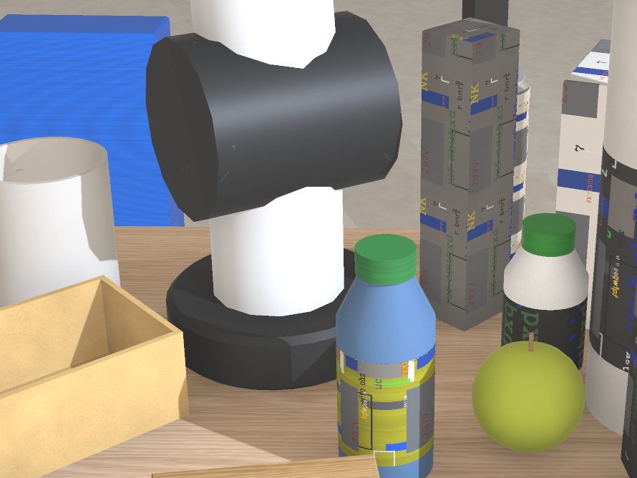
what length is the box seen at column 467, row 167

194 mm, roughly.

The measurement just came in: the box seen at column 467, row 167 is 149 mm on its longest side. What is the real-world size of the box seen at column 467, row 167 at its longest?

149 mm end to end.

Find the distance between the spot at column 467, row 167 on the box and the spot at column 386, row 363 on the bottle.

It comes to 133 mm.

